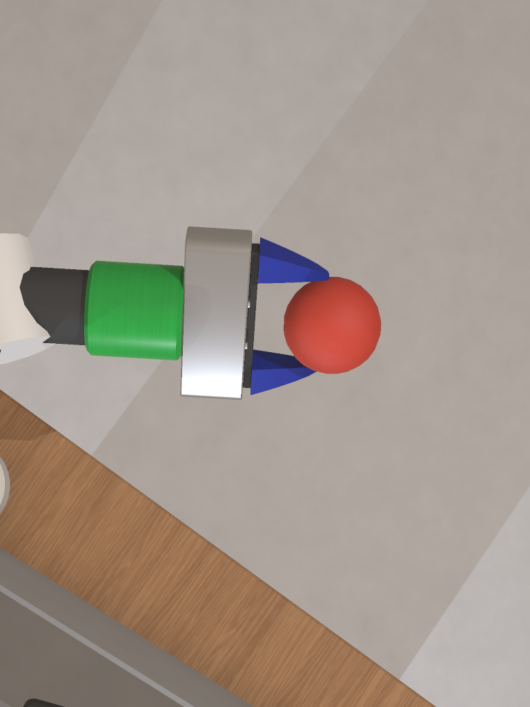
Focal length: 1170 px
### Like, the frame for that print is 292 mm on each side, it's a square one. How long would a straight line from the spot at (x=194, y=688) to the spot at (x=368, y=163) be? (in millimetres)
1152 mm

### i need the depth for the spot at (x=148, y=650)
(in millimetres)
1111 mm

